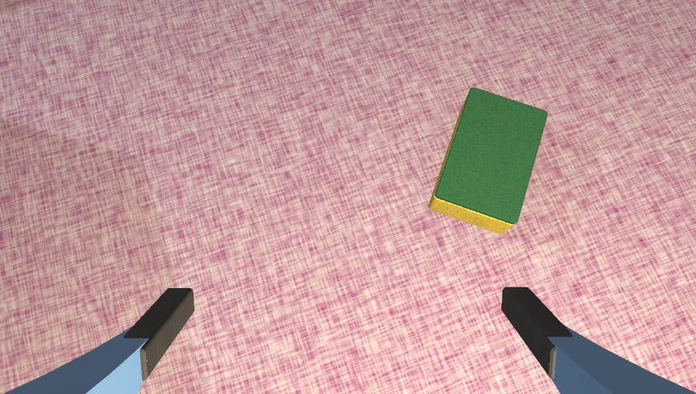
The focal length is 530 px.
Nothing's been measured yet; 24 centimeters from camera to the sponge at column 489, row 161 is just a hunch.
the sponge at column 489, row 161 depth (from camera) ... 44 centimeters
